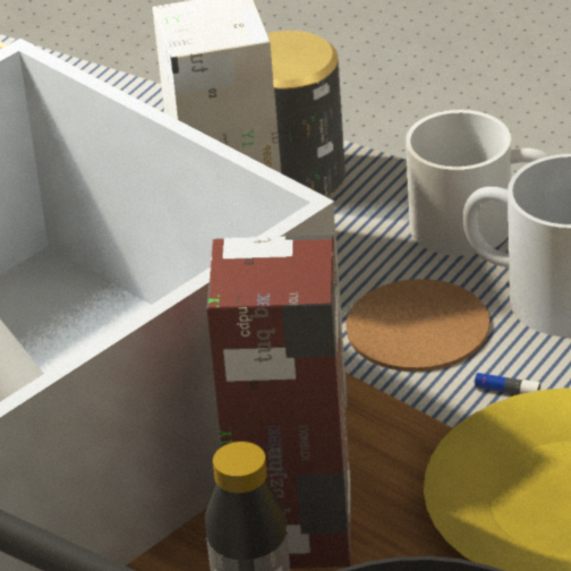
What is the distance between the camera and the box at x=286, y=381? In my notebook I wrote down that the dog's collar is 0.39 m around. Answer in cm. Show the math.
Real span ≈ 7.5 cm
Endpoints: (218, 406), (343, 398)
Span in pixels = √((343 - 218)² + (406 - 398)²) = 125 px
Focal length ≈ 2750 px
Depth = focal length · real span / span in pixels = 2750 · 7.5 / 125 = 165.0 cm
